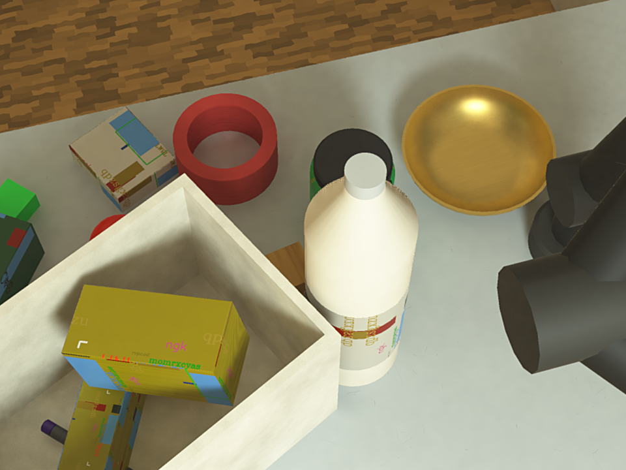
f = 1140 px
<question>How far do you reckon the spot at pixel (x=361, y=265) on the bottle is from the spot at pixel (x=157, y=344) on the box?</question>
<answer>17.7 centimeters</answer>
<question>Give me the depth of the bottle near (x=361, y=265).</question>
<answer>84.9 centimeters</answer>
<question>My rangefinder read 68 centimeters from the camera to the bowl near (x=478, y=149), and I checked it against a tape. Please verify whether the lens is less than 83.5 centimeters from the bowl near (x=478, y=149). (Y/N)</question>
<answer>Y</answer>
